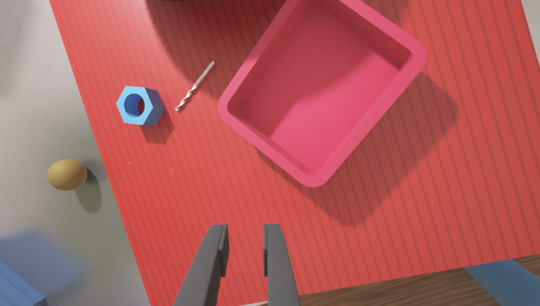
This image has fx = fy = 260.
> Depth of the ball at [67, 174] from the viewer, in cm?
23.7 cm
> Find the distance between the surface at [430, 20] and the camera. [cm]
18.7 cm
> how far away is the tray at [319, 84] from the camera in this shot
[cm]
20.4 cm
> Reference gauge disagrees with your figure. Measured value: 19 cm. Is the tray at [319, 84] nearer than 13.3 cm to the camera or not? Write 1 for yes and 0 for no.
0
